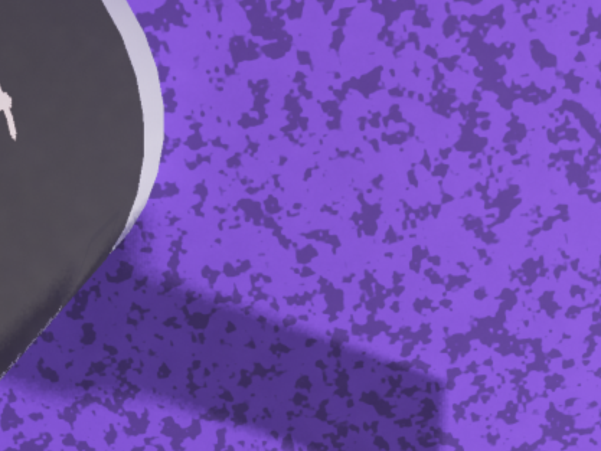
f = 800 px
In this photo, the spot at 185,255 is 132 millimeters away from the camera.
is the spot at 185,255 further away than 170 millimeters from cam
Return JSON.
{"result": false}
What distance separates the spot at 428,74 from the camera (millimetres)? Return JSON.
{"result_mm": 124}
